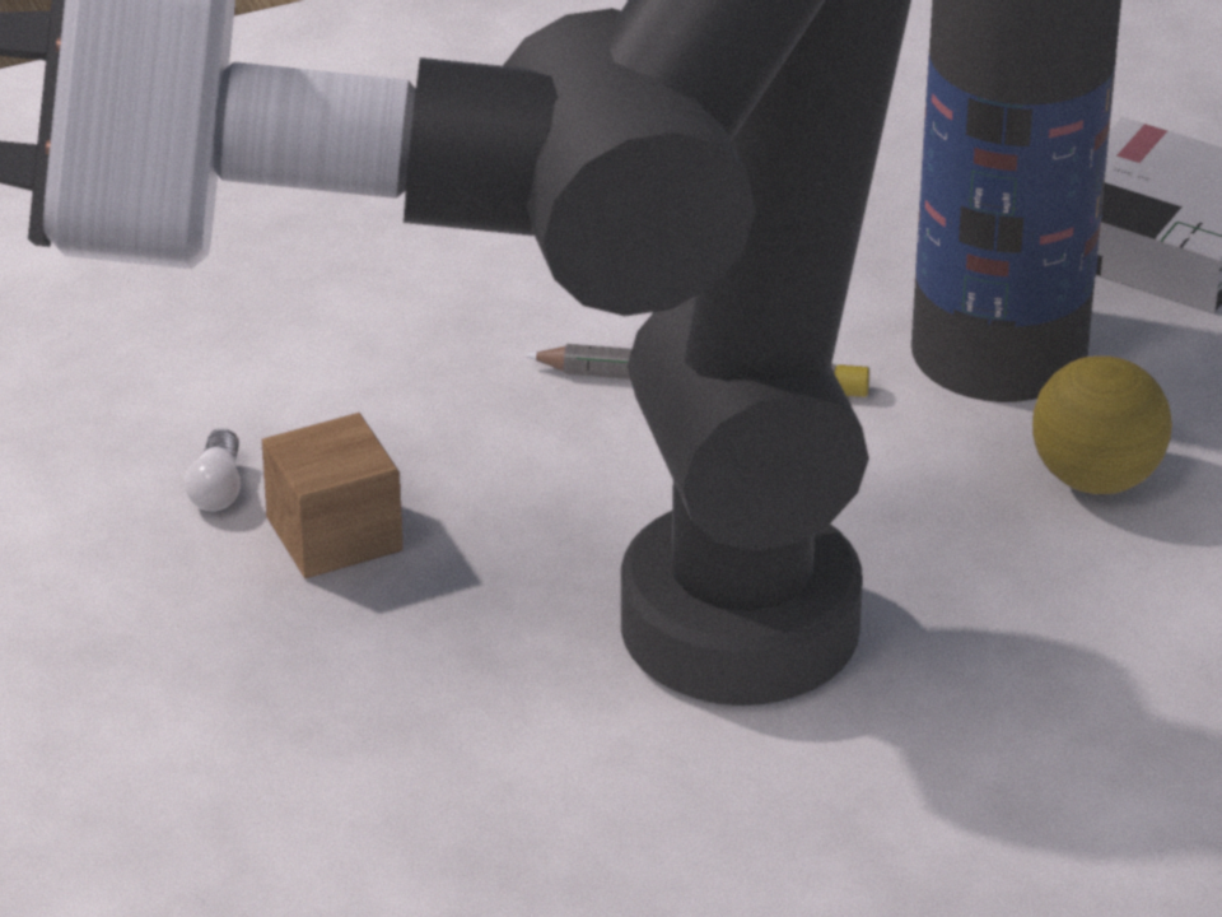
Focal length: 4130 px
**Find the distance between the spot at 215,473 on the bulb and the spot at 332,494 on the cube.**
roughly 0.07 m

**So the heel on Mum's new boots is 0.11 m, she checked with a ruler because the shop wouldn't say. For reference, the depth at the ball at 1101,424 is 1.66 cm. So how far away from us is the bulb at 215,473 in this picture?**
roughly 1.69 m

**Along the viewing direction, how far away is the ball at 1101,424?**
It looks closer to 1.66 m, so I'd double-check that 1.66 cm.

